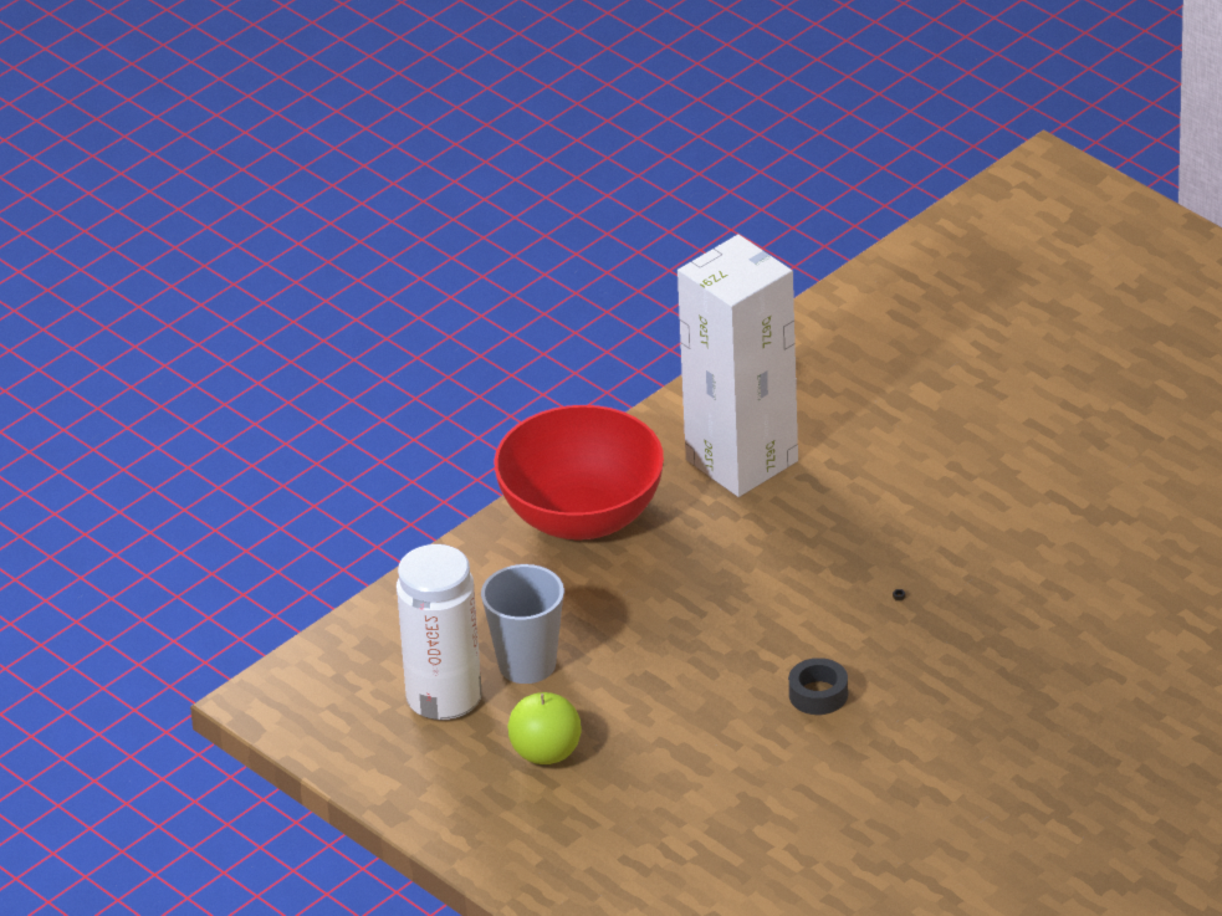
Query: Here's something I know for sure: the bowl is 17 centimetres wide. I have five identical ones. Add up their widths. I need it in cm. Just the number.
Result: 85
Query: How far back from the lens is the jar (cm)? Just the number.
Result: 601
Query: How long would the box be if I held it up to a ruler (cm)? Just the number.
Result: 27
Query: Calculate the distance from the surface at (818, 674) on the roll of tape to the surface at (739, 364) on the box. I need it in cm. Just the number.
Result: 34
